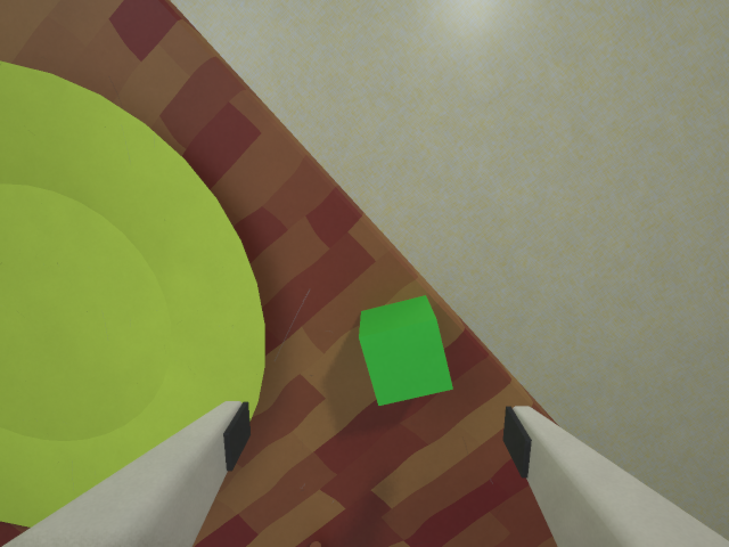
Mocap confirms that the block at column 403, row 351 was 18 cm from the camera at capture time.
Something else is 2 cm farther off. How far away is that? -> 20 cm
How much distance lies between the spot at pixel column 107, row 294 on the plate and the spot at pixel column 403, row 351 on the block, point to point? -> ~16.4 cm
